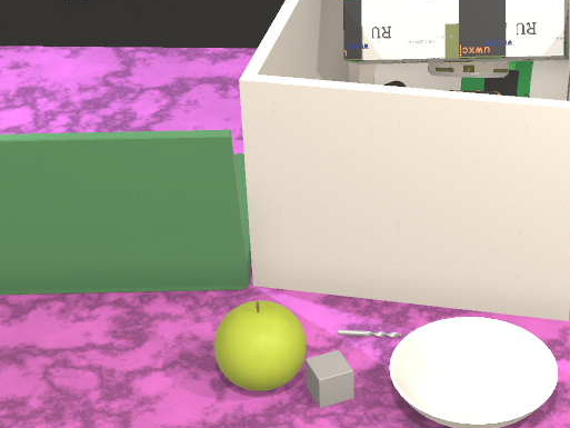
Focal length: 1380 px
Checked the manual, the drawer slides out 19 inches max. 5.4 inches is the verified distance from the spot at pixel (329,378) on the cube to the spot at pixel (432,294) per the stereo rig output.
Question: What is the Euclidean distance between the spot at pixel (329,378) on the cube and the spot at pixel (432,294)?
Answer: 5.4 inches

